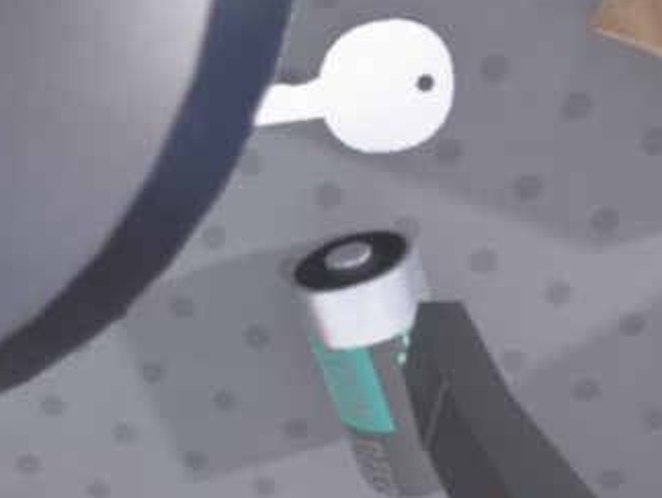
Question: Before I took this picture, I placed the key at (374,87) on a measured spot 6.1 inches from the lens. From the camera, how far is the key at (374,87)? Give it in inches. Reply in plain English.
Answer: Based on your figure, 6.1 inches.

